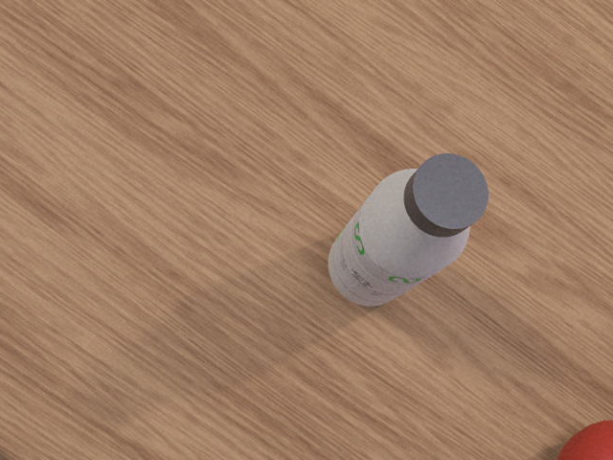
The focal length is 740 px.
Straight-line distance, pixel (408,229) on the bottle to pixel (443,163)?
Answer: ~0.031m
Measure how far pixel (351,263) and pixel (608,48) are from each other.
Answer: ~0.248m
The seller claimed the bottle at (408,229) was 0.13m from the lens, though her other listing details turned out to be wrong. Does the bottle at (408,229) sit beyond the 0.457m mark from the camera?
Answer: nope
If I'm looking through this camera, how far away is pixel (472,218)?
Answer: ~0.274m
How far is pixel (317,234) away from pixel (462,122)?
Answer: ~0.115m
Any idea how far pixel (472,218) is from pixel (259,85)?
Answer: ~0.193m
